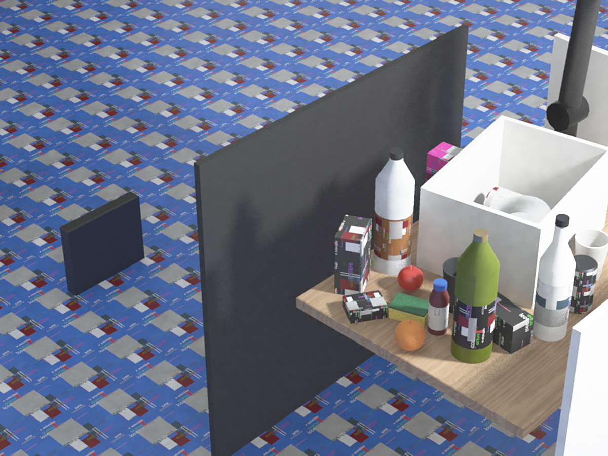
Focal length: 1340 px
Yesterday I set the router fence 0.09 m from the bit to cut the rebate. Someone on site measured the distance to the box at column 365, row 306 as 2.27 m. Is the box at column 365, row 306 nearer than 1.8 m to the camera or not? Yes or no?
No
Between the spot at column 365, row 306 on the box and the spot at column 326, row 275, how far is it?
0.52 m
